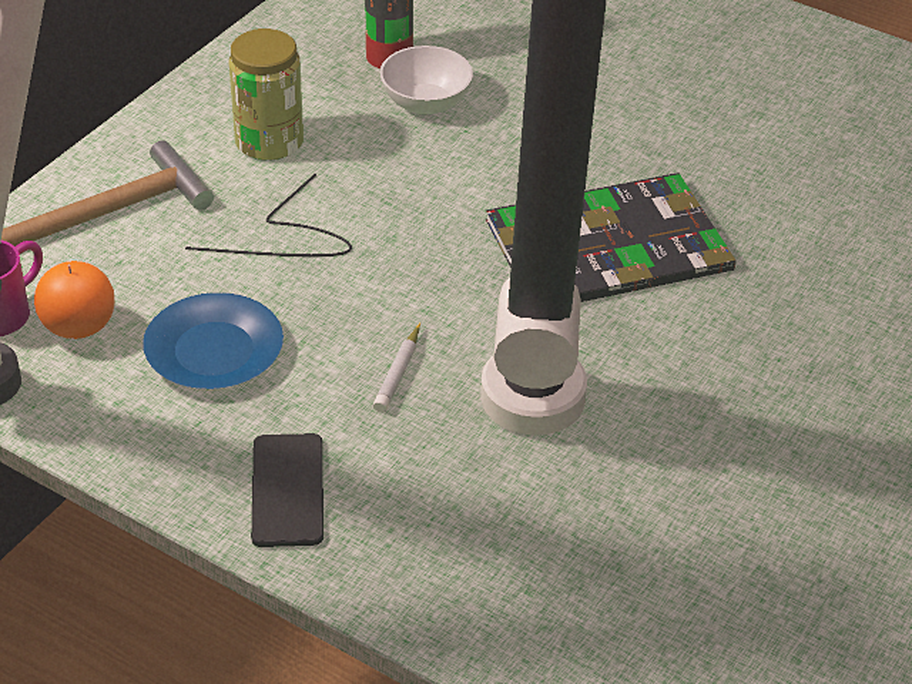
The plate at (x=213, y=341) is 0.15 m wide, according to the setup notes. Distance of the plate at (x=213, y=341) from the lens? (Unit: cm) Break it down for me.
True size = 15.0 cm, as given
Opposite edges: (144, 340), (282, 340)
Size in pixels = 282 - 144 = 138 px
Focal length ≈ 1880 px
Distance = focal length · true size / size in pixels = 1880 · 15.0 / 138 = 204.3 cm
